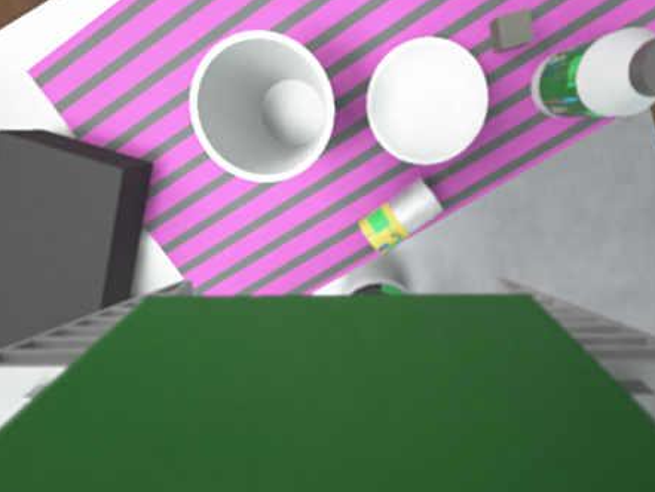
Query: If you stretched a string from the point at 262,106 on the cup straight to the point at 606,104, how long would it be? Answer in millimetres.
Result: About 240 mm.
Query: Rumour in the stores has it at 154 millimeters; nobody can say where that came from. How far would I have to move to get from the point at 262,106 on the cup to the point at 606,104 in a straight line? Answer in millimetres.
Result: About 240 mm.
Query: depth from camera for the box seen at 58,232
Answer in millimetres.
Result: About 342 mm.
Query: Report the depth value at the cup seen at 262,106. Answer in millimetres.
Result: About 346 mm.
